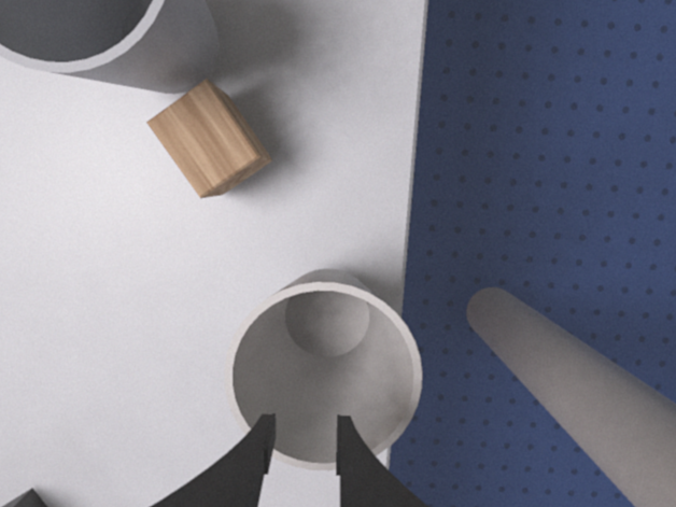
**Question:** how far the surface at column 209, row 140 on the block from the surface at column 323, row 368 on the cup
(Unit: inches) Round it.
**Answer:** 5

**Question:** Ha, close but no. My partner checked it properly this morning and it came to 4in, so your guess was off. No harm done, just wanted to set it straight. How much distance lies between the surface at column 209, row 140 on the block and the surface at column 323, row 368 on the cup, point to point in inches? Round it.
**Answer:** 4

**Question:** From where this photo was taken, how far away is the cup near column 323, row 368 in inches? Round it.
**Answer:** 8

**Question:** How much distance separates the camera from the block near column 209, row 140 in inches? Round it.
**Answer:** 7

